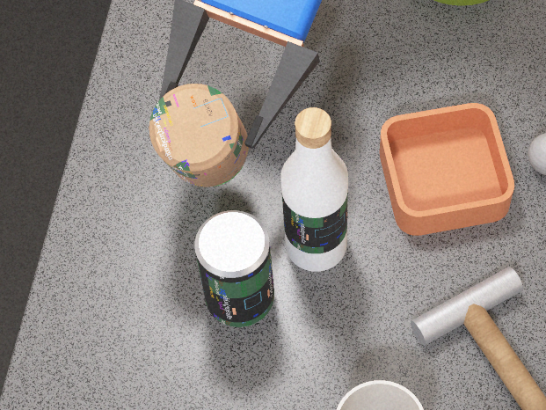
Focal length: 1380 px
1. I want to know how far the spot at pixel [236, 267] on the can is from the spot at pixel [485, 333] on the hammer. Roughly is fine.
25 cm.
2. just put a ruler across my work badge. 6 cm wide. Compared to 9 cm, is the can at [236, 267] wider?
No.
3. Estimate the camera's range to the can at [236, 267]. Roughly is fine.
121 cm.
